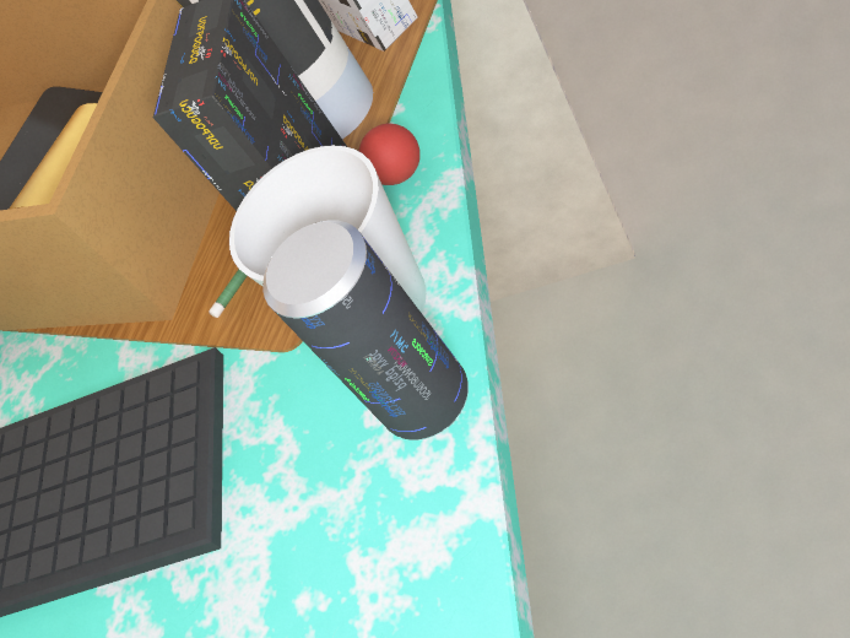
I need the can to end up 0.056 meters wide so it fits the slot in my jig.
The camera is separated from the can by 0.451 meters.
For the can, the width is 0.051 meters.
